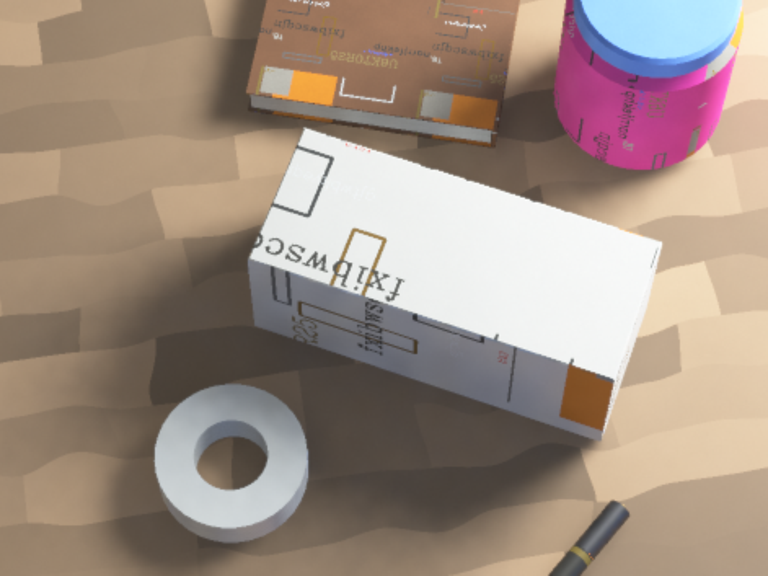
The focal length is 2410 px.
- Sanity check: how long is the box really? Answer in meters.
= 0.164
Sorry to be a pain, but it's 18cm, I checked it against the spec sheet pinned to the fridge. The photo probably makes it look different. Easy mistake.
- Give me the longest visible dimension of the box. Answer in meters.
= 0.18
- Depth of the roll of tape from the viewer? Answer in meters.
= 1.139
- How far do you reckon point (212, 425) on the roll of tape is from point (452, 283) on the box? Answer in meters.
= 0.134
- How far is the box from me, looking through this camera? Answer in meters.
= 1.11
